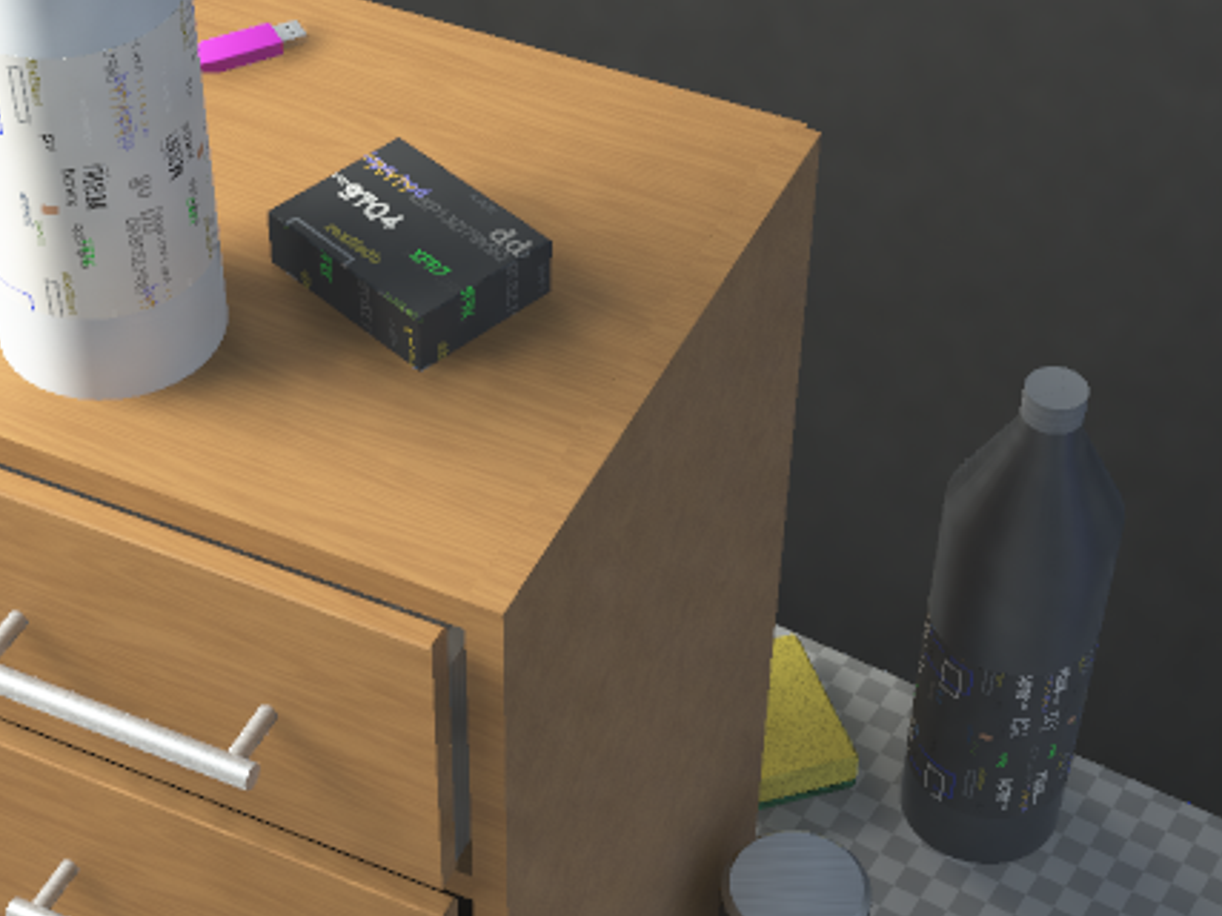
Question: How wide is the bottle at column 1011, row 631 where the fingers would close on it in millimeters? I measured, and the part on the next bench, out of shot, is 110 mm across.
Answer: Roughly 83 mm.

